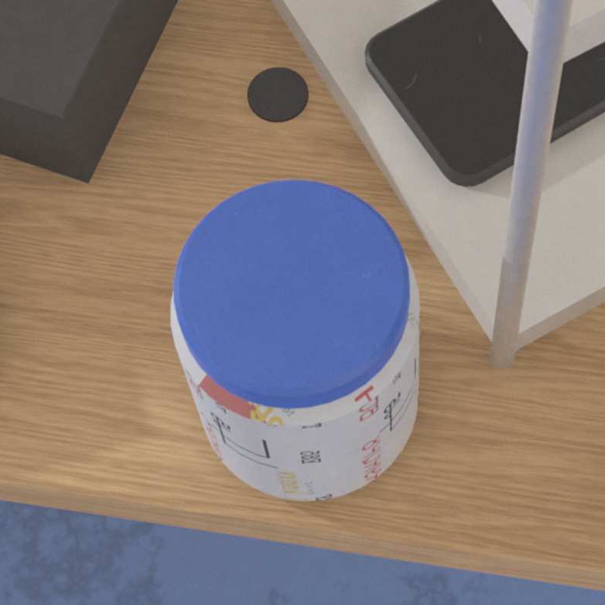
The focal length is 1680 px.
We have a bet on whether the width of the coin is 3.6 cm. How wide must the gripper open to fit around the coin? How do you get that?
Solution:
Distance ~ 67.0 cm
Opposite edges: (247, 94), (308, 94)
Size in pixels = 308 - 247 = 61 px
Physical size = distance * size in pixels / focal length = 67.0 * 61 / 1680 = 2.4 cm
